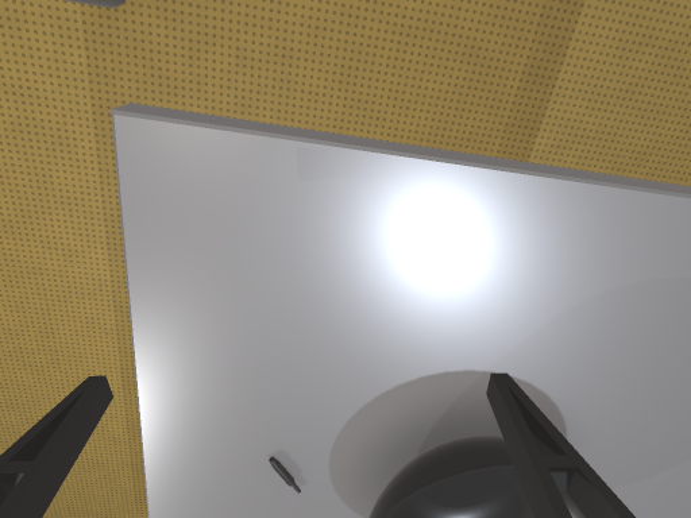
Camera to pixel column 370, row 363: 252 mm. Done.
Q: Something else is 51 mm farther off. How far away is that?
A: 303 mm
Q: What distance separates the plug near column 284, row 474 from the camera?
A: about 286 mm
